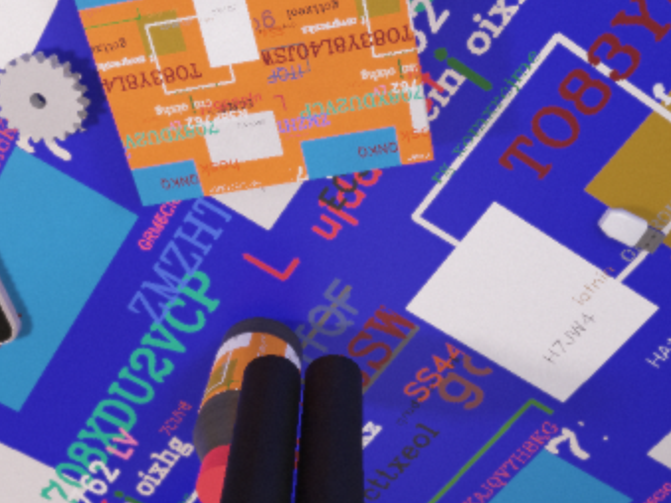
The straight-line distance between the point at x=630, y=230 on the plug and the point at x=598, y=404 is 118 millimetres.
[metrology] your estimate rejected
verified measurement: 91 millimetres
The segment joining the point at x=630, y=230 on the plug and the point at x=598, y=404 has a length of 91 millimetres.
